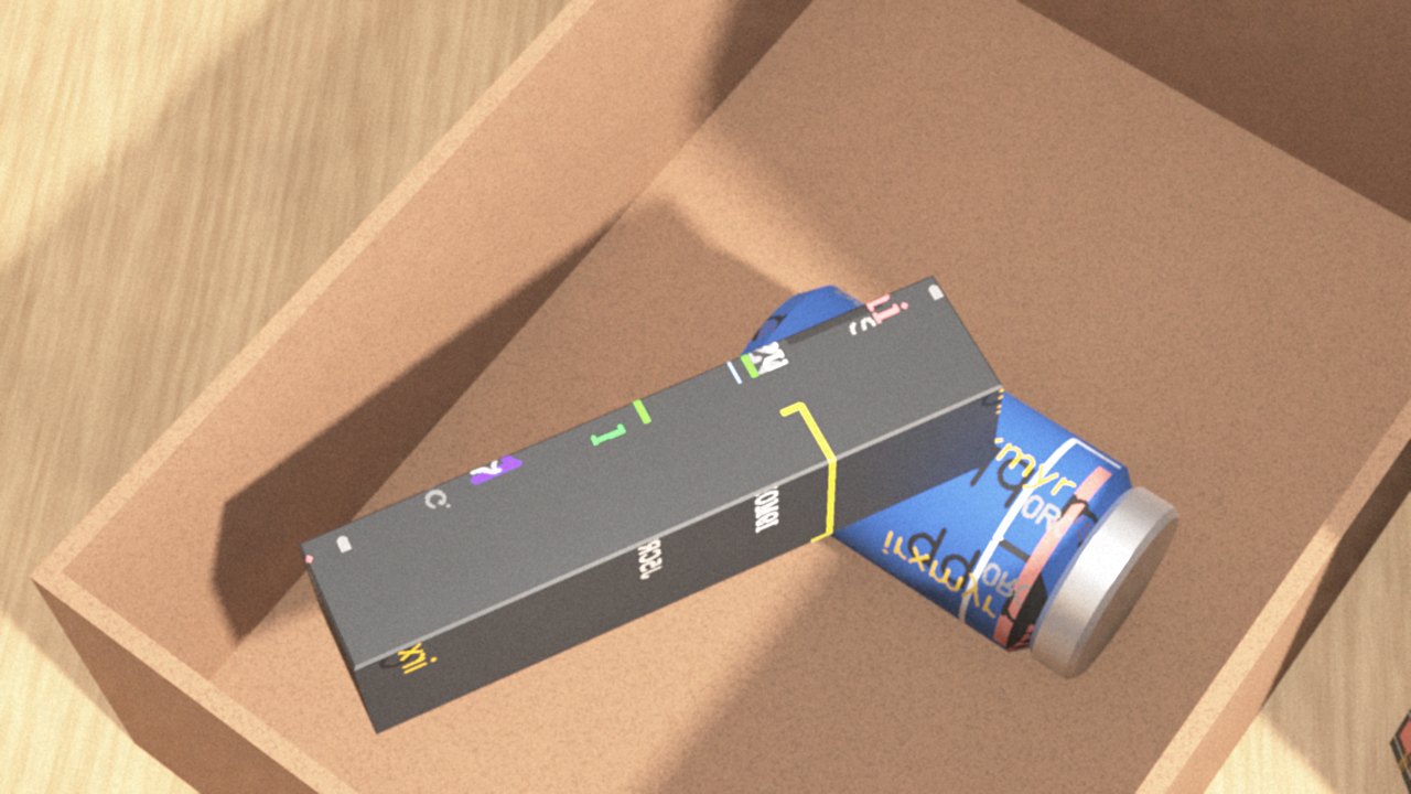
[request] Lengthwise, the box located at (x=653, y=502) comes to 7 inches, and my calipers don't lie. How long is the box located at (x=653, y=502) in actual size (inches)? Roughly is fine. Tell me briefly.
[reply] The longest visible dimension of the box located at (x=653, y=502) is 7 inches.
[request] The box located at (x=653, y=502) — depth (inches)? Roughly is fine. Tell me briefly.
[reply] In camera coordinates, the box located at (x=653, y=502) has a depth of 25 inches.
